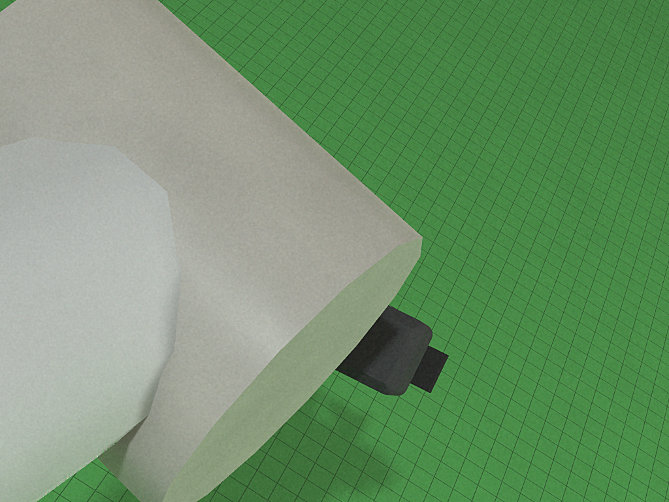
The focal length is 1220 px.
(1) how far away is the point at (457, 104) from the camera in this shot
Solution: 127.2 centimeters
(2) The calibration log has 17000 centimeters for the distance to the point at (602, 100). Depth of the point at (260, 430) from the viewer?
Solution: 32.1 centimeters
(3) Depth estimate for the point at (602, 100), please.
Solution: I think there's been a mix-up: it looks like 139.8 centimeters, not 17000 centimeters.
